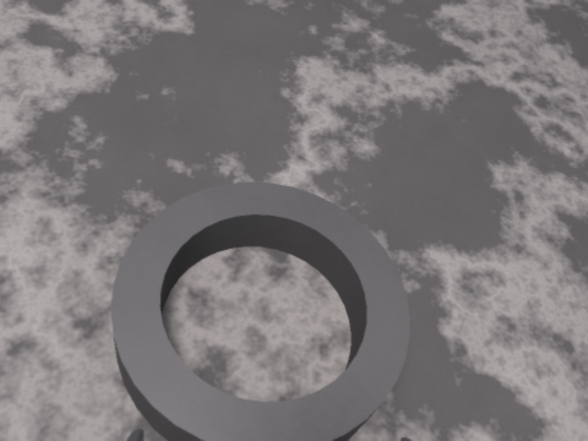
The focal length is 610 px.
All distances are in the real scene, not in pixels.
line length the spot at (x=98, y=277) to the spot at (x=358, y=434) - 117 mm.
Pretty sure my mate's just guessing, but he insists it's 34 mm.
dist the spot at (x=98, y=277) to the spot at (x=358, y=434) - 117 mm.
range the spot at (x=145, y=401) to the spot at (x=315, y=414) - 56 mm.
